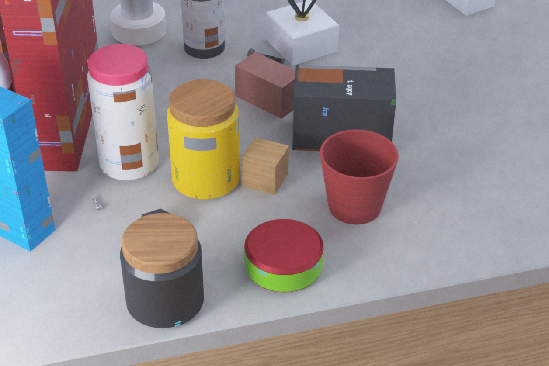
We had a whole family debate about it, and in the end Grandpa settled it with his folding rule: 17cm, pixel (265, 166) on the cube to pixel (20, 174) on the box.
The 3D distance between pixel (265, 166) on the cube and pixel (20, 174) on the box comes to 17cm.
